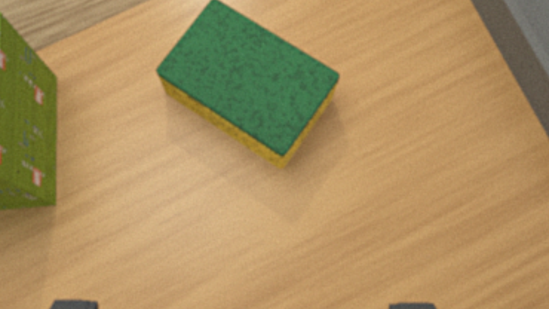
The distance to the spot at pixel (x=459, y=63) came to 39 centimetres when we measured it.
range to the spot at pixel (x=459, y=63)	39 centimetres
